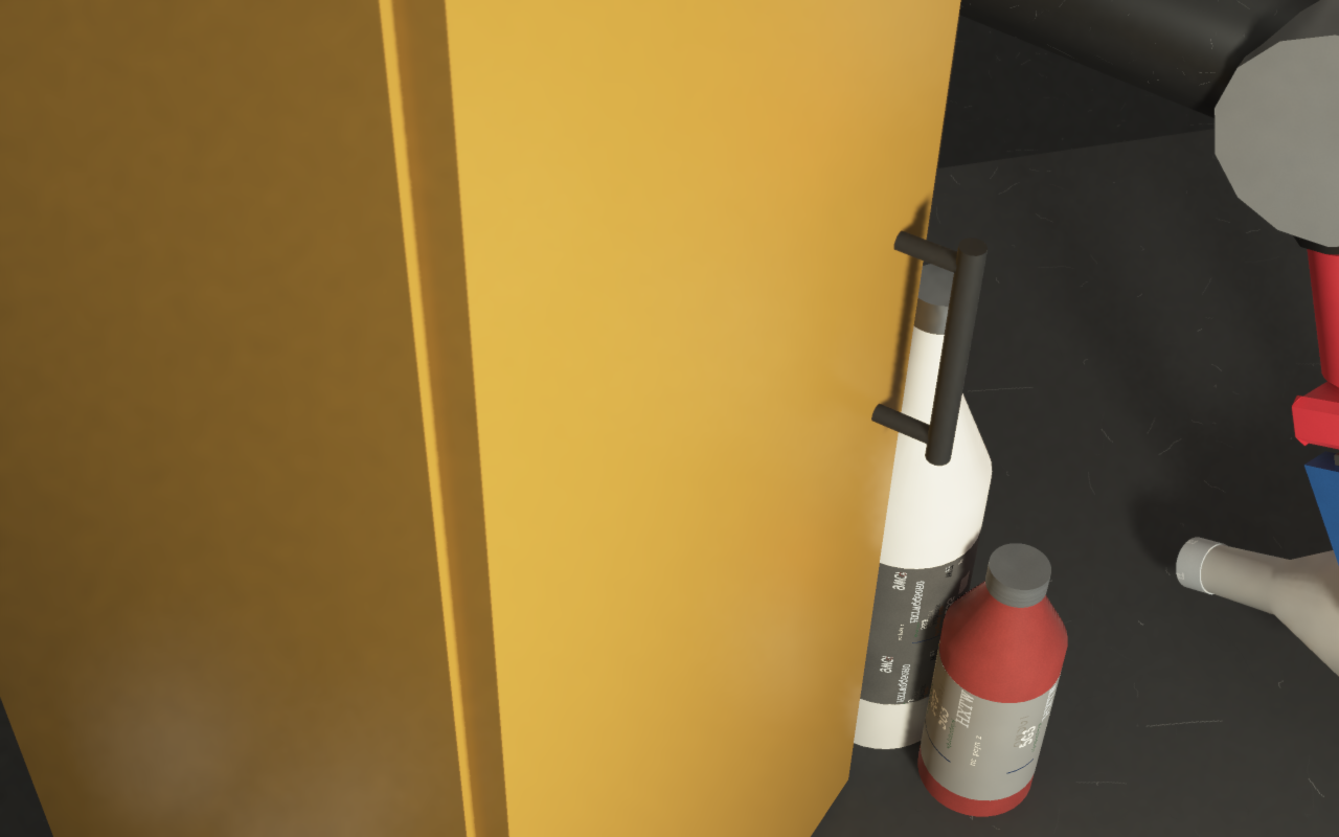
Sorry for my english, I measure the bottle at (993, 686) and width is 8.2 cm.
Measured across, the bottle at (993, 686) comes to 8.2 cm.
